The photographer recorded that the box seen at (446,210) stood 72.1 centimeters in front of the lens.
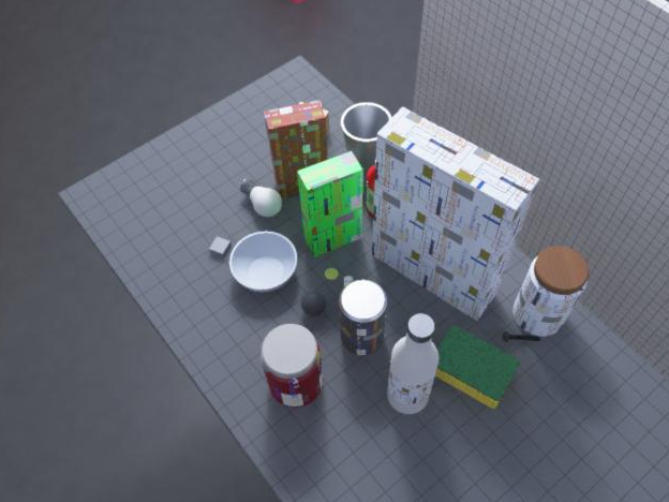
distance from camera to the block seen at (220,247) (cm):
90.8
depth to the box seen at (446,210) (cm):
72.1
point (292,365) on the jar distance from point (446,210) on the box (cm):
23.3
